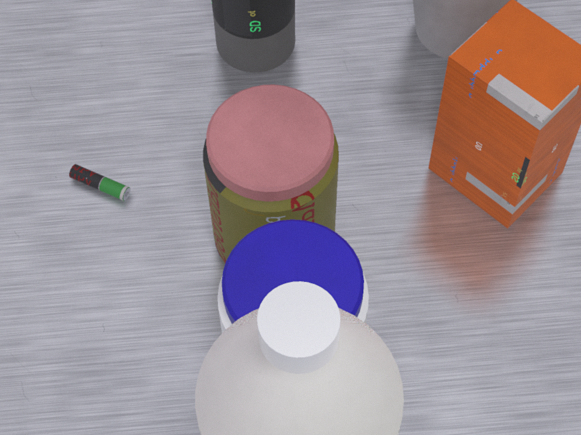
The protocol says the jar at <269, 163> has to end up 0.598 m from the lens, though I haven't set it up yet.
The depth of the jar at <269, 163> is 0.667 m.
